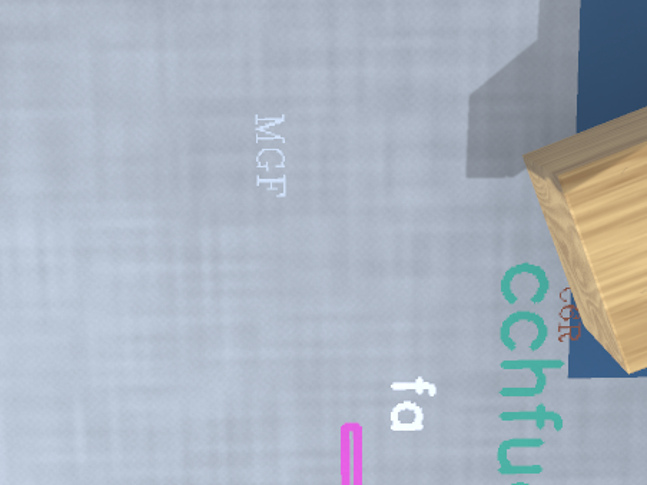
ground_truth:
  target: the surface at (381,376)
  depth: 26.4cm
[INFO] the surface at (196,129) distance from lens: 24.9cm
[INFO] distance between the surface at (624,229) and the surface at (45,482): 17.1cm
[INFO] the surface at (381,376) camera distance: 26.4cm
